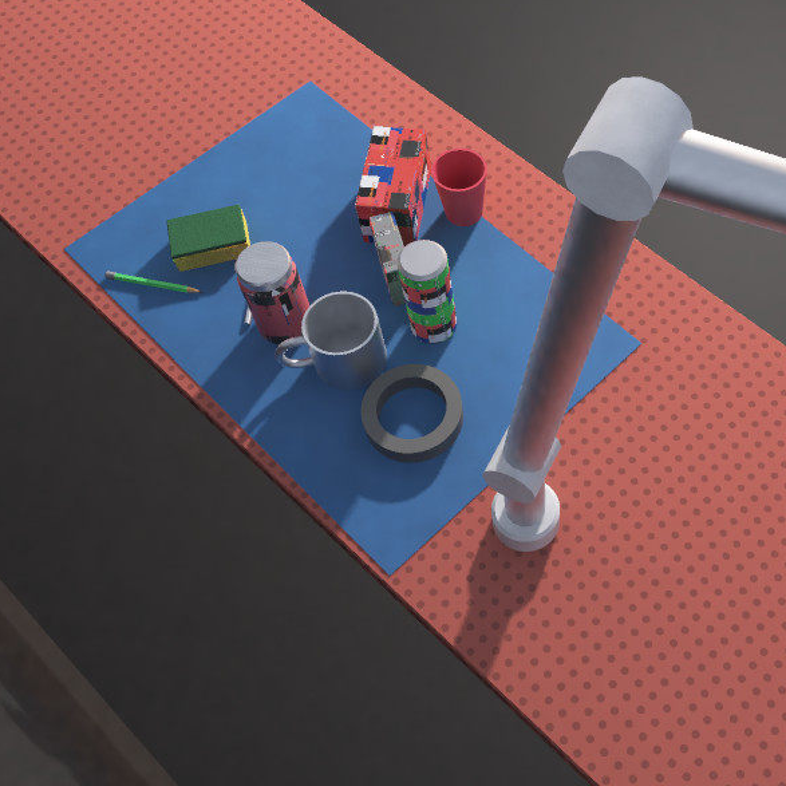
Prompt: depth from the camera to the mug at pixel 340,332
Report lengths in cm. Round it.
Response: 127 centimeters

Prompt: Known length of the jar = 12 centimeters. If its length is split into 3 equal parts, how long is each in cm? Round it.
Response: 4 centimeters

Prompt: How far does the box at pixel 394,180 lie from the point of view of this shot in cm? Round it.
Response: 135 centimeters

